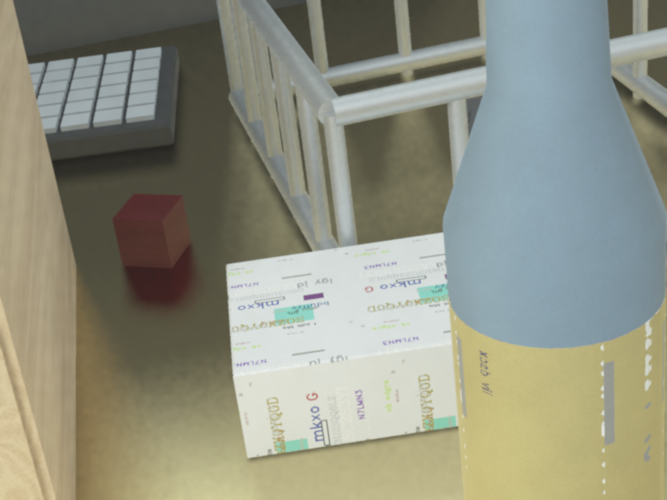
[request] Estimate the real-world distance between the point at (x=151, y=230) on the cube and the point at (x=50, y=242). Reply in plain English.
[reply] Around 7.7 cm.
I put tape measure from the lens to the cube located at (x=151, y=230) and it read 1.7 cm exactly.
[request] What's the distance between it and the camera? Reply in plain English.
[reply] I think there's been a mix-up: it looks like 63.4 cm, not 1.7 cm.
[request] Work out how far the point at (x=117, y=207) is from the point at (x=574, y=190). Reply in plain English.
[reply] Close to 41.3 cm.
